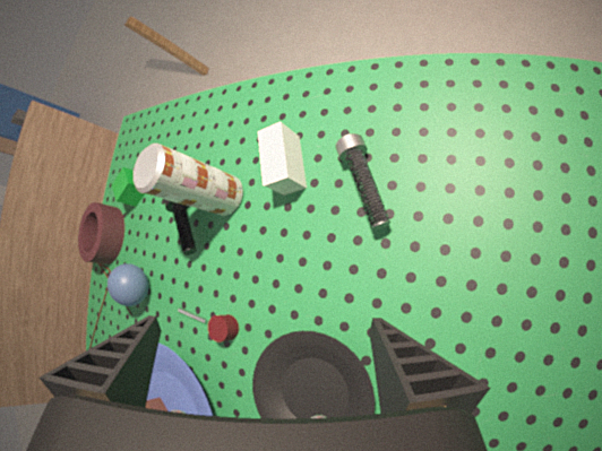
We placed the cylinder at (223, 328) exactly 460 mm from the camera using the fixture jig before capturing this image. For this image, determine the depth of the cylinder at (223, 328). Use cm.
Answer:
46 centimetres
